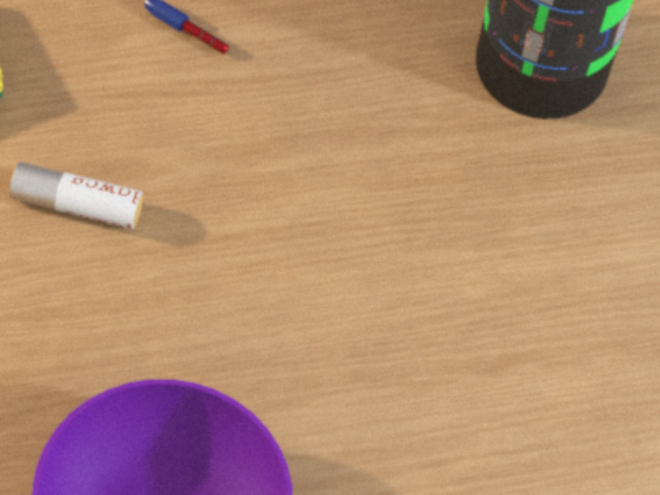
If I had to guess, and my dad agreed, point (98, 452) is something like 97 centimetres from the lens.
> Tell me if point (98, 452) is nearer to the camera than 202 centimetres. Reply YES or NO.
YES.
